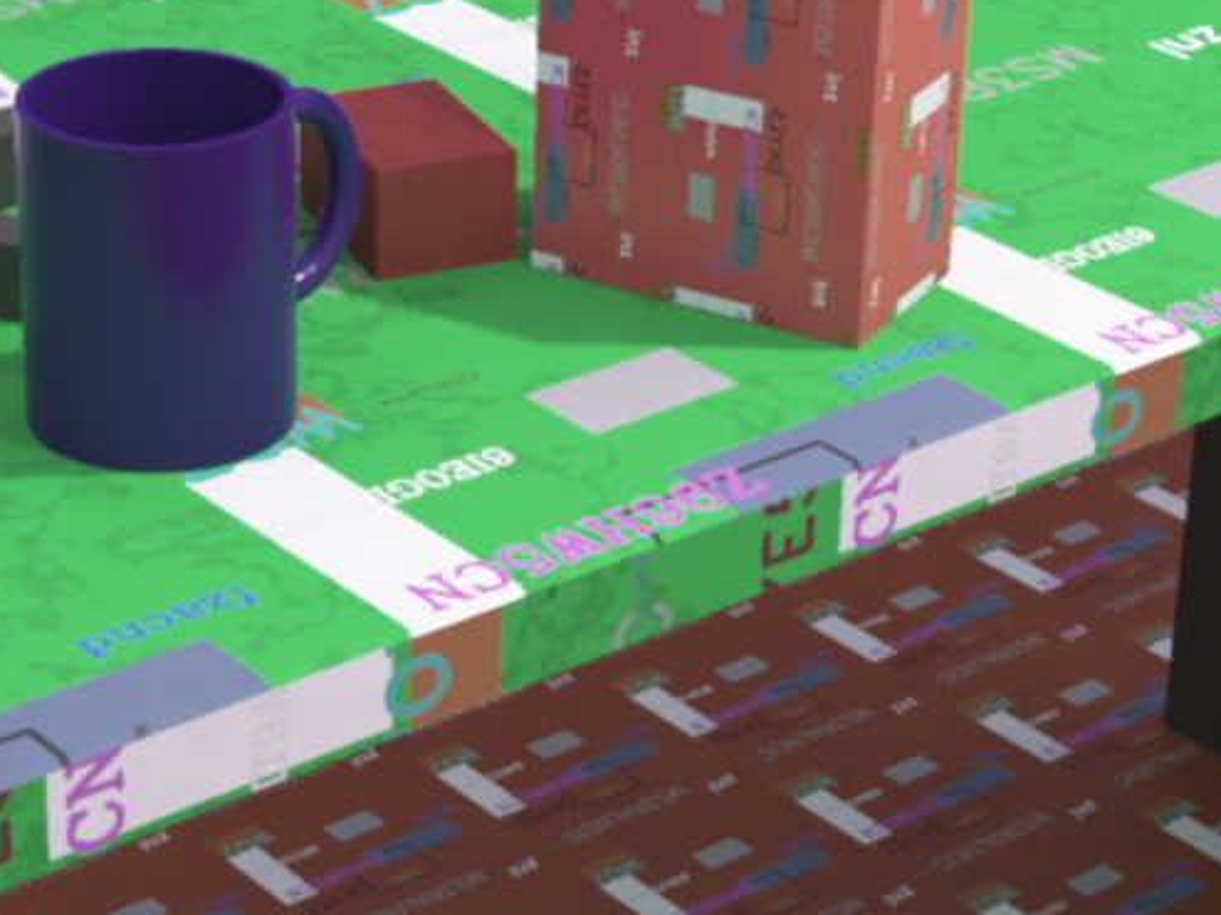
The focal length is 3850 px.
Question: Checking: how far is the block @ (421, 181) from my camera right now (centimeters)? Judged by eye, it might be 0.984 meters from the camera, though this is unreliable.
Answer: 111.3cm

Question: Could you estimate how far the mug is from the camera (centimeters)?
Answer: 98cm

